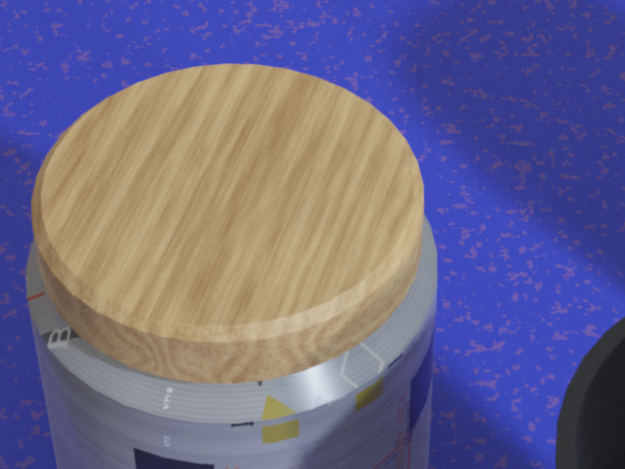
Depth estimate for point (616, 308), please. 45.3 centimetres.
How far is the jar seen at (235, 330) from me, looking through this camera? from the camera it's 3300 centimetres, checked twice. 3300 centimetres can't be right. It looks like about 32.4 centimetres.
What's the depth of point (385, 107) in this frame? 50.3 centimetres.
